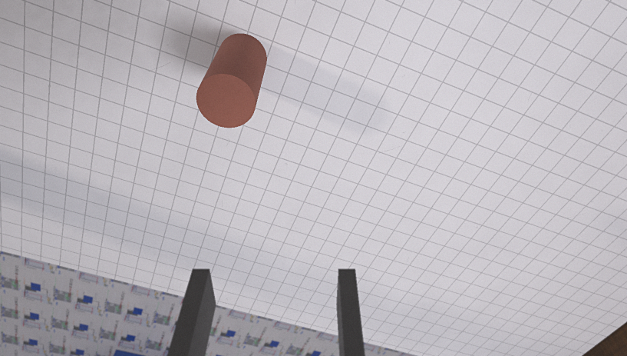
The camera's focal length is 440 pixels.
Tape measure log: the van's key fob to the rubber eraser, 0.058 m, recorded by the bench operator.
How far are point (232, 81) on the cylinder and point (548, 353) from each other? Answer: That's roughly 0.422 m.
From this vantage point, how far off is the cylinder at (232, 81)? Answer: Approximately 0.21 m.
